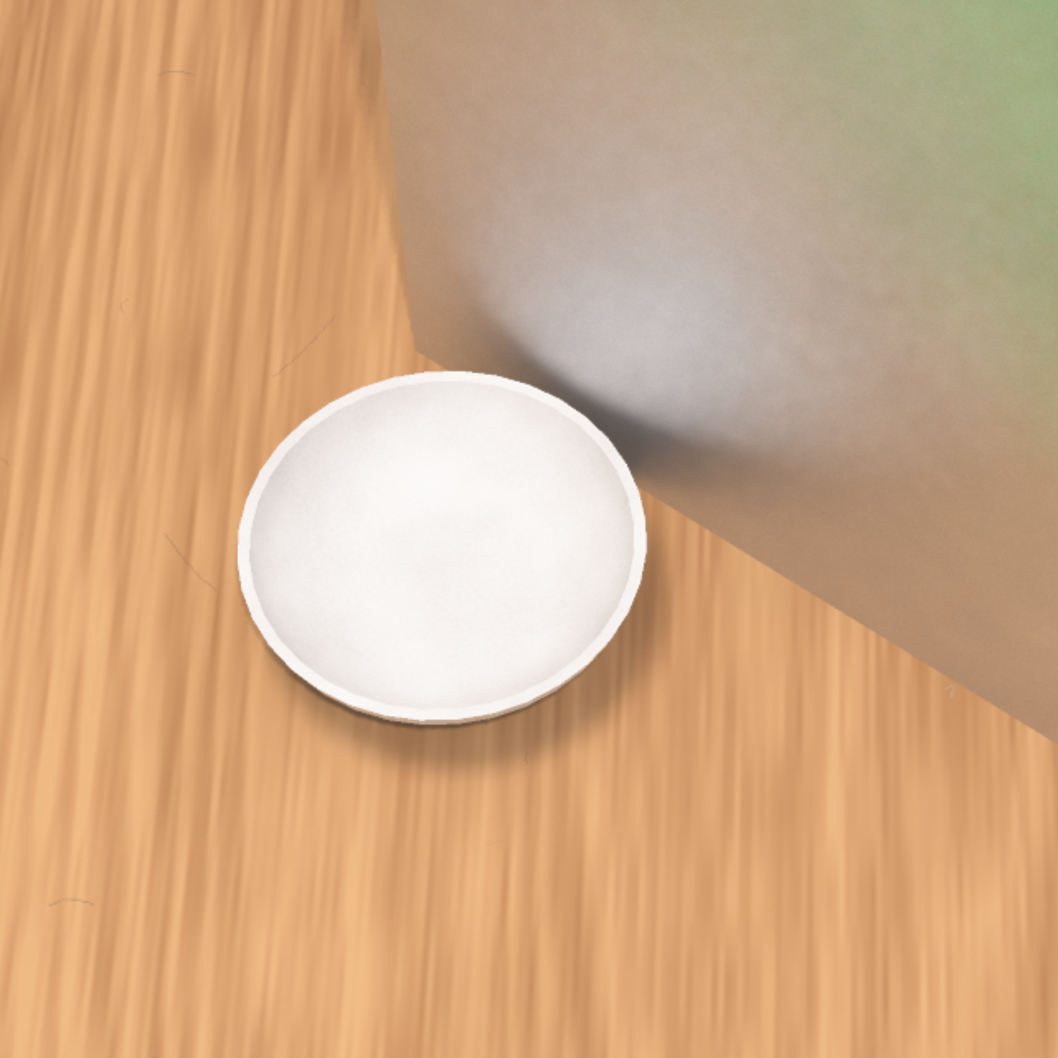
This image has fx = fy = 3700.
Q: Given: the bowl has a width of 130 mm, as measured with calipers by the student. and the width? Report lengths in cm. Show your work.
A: Actual size = 13.0 cm (given)
No estimate is needed, so the answer is 13.0 cm.
